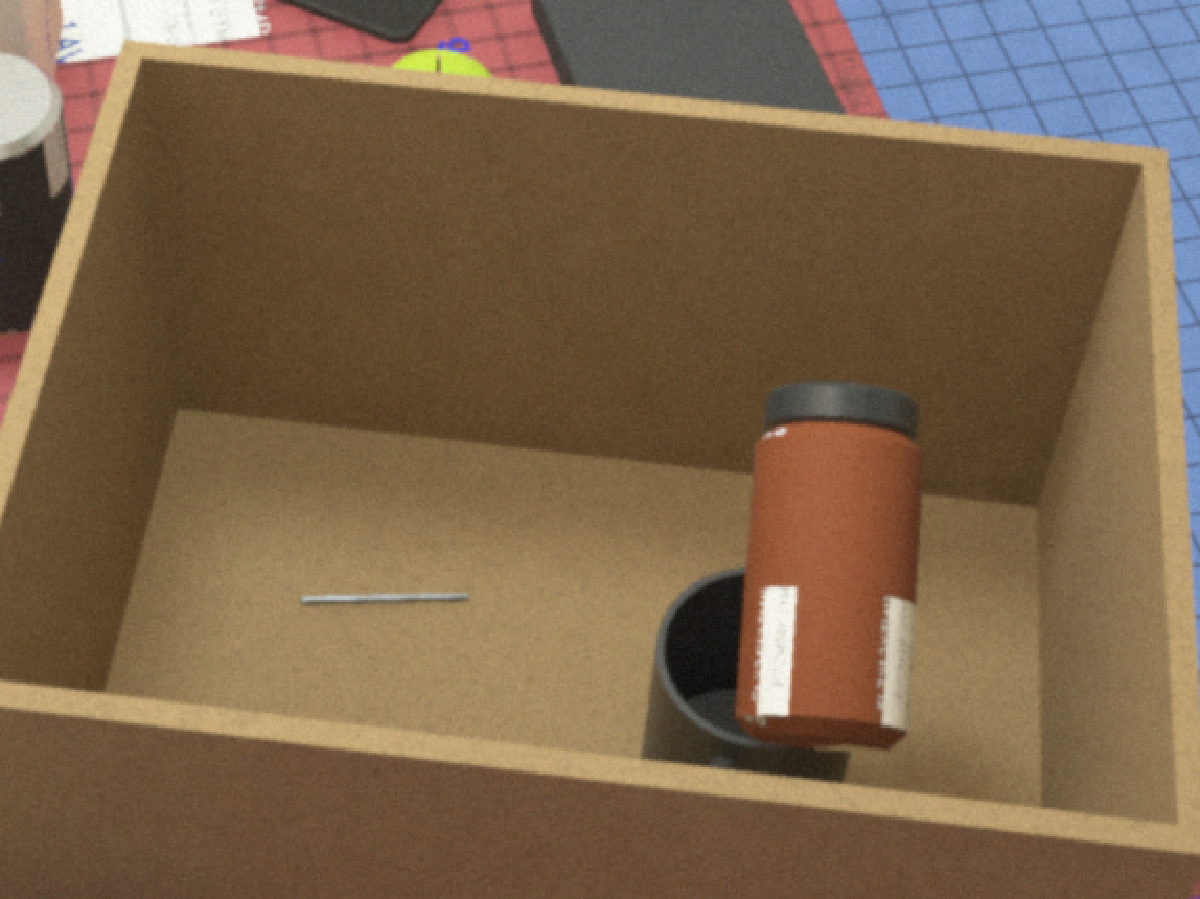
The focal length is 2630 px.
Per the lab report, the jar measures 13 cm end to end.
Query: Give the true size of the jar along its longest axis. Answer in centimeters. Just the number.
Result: 13
